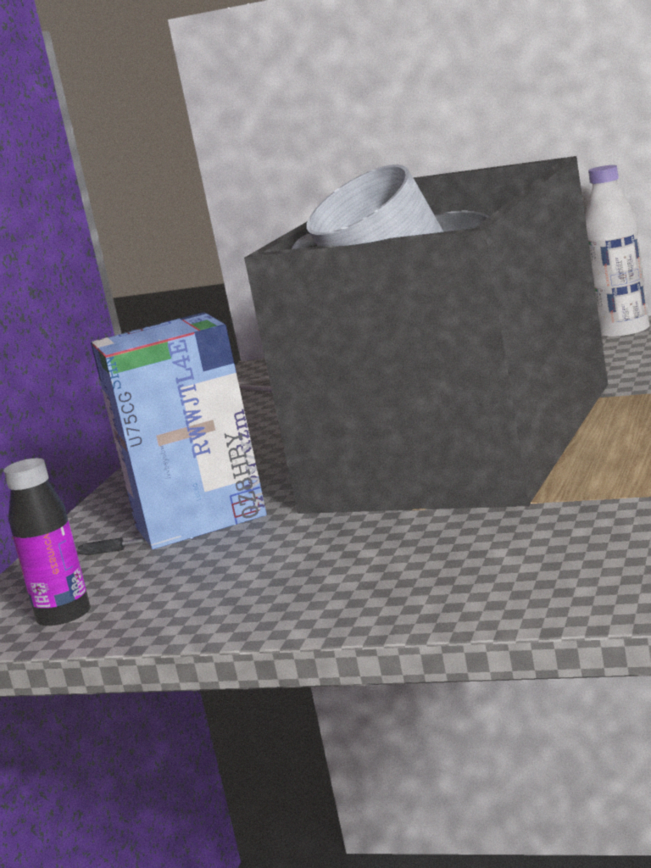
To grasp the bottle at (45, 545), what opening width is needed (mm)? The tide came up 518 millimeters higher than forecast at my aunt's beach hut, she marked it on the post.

~41 millimeters

